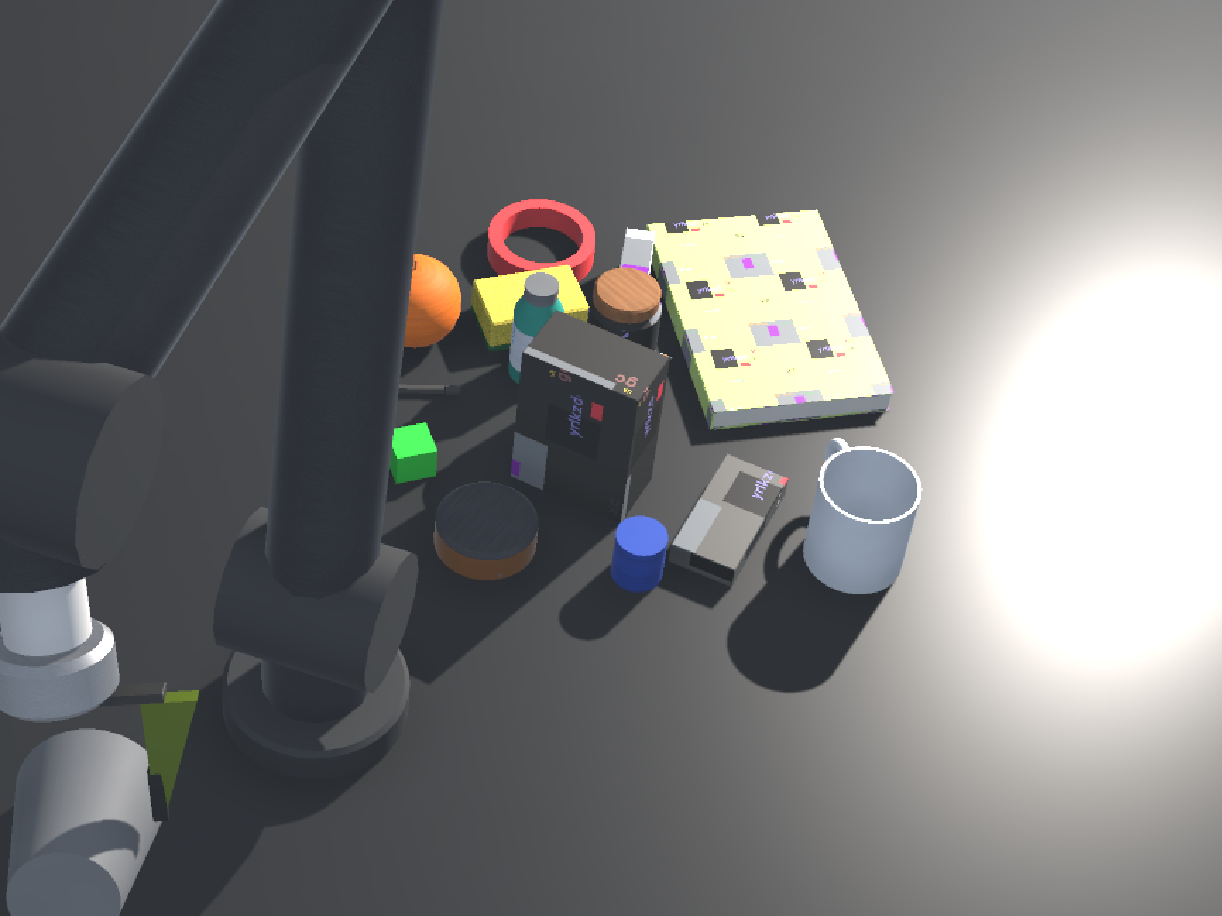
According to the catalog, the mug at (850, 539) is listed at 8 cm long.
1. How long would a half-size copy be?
4 cm.
